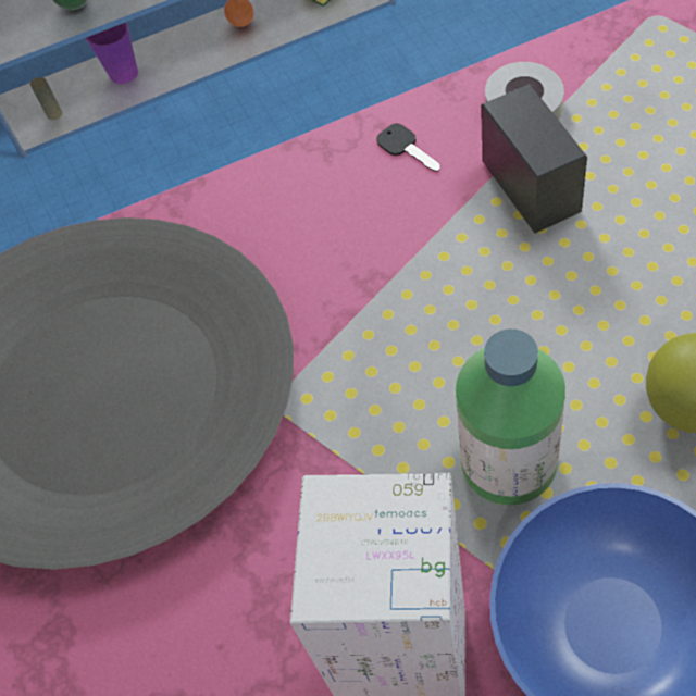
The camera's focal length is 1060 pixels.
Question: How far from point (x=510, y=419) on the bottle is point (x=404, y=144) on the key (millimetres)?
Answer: ~330 millimetres

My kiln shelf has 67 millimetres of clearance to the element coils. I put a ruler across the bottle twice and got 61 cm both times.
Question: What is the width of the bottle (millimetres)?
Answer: 61 cm can't be right. It looks like about 61 millimetres.

